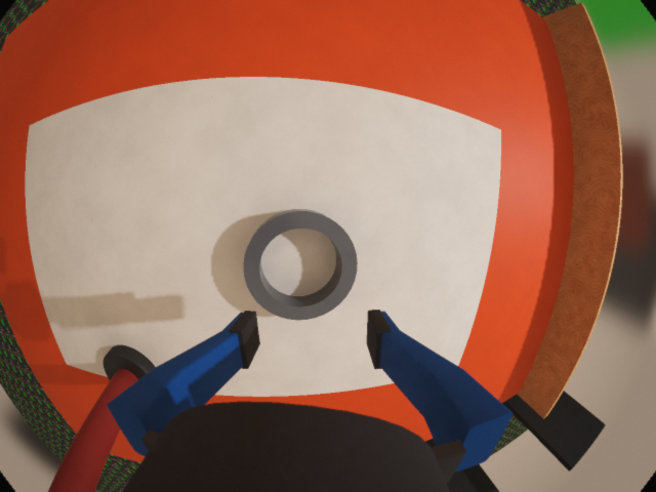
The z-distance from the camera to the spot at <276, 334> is 10.2 in.
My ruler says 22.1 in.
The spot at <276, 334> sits 22.1 in from the camera.
